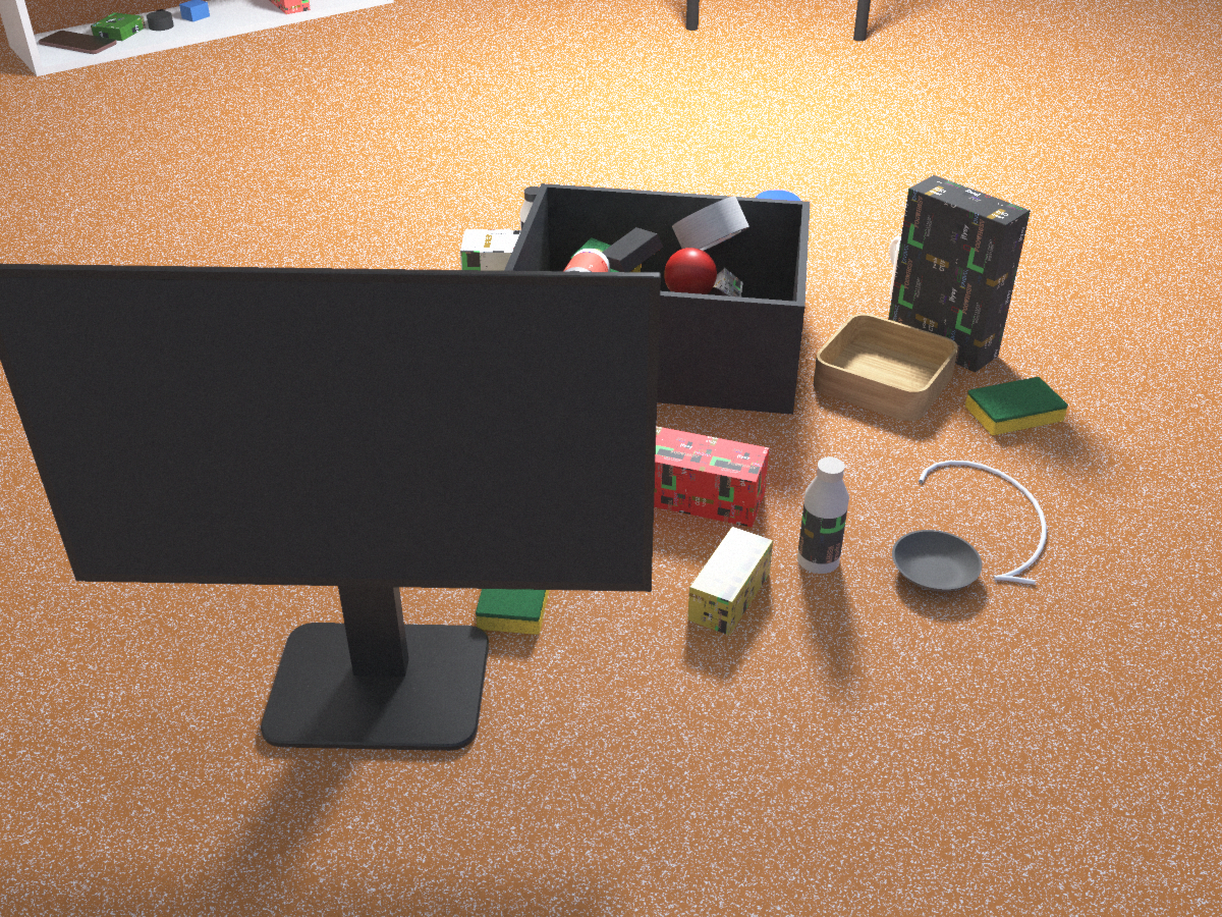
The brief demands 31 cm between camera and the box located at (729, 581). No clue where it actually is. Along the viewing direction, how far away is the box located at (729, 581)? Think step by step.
Physical span ≈ 6.4 cm
Edges: (706, 565), (754, 595)
Apparent span = √((754 − 706)² + (595 − 565)²) = 57 px
Focal length ≈ 1290 px
Distance from the camera = focal length × physical span / apparent span = 1290 × 6.4 / 57 = 144.8 cm
